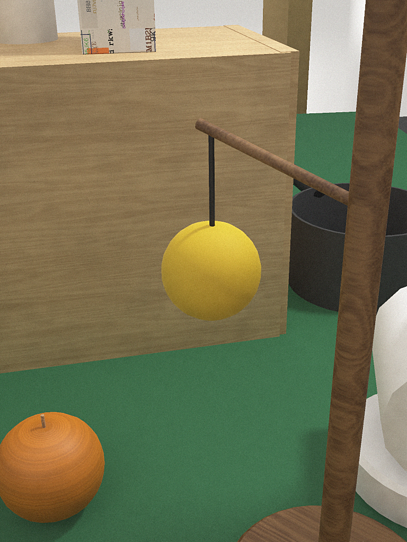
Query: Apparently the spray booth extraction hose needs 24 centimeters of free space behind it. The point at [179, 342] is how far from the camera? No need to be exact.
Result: 67 centimeters
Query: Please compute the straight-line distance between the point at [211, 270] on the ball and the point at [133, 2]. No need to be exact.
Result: 32 centimeters
